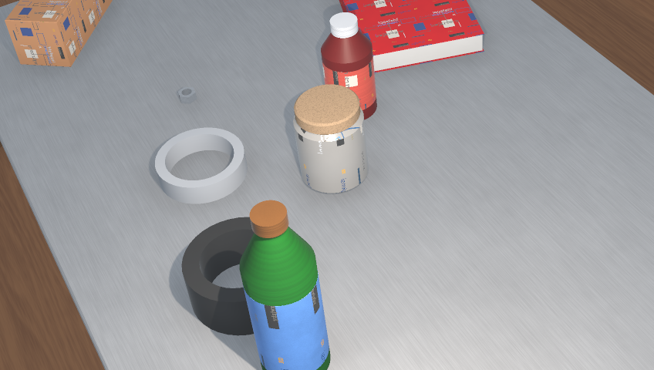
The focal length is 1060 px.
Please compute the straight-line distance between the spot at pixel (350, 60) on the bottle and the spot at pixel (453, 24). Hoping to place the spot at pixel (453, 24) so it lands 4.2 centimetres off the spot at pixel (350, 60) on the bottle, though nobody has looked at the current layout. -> 19.4 centimetres
